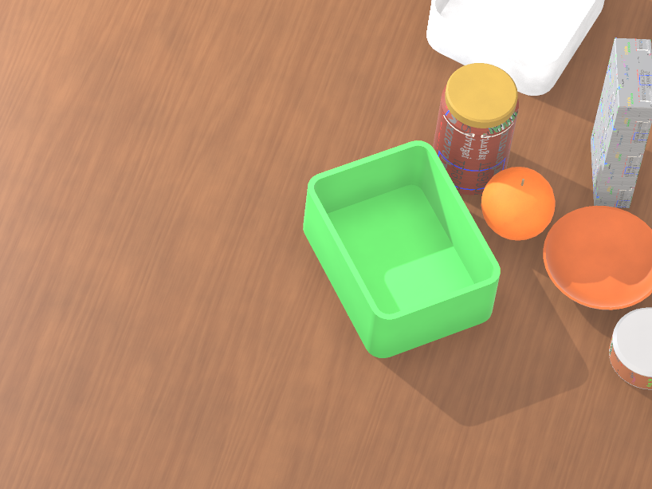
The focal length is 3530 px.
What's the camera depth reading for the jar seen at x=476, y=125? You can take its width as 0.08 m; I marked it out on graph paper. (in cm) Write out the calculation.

Real span ≈ 8.0 cm, as given
Edge pixels: (437, 121), (513, 136)
Span in the image = sqrt((513 - 437)^2 + (136 - 121)^2) = 77 px
Depth = focal length * real span / span in the image = 3530 * 8.0 / 77 = 366.8 cm
